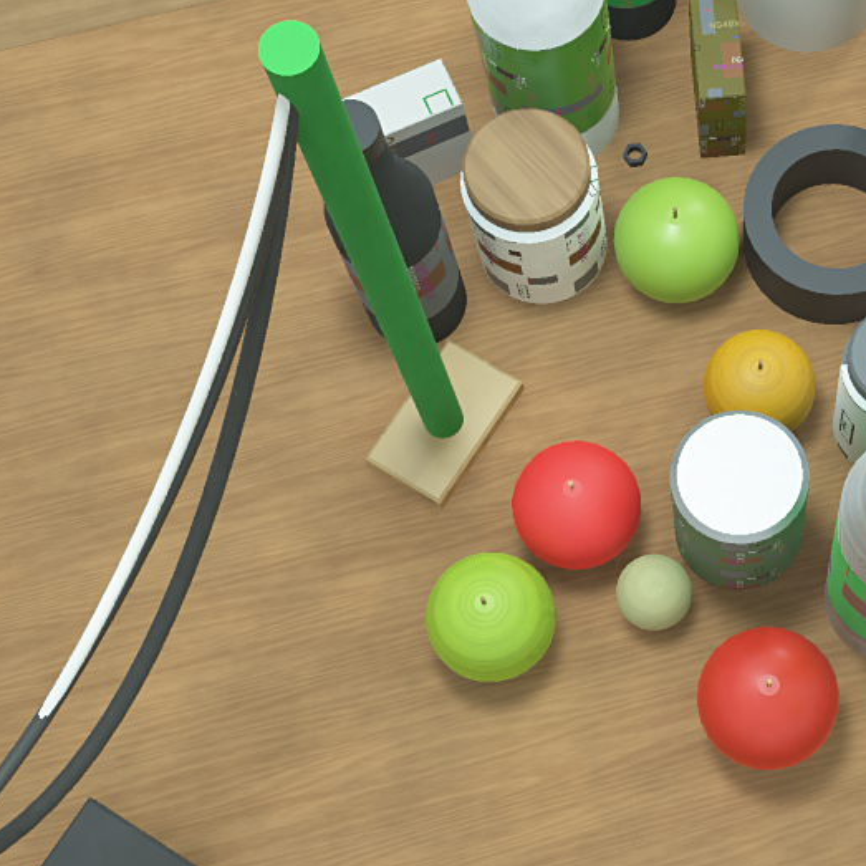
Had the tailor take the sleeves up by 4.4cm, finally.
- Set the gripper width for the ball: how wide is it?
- 4.1cm
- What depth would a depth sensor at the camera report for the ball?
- 113.4cm
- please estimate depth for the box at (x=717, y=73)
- 119.3cm
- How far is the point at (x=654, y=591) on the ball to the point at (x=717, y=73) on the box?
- 30.4cm
